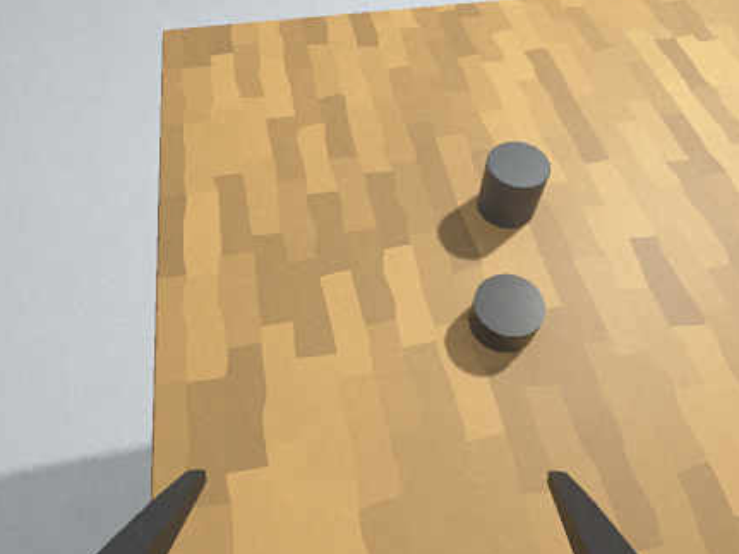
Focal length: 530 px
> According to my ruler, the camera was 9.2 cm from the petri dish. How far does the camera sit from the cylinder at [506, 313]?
Measured from the camera, the cylinder at [506, 313] is 33.9 cm away.
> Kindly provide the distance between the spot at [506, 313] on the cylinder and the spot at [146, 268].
The Euclidean distance from the spot at [506, 313] on the cylinder to the spot at [146, 268] measures 111.5 cm.
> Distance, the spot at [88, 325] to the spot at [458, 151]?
The spot at [88, 325] and the spot at [458, 151] are 103.5 cm apart.
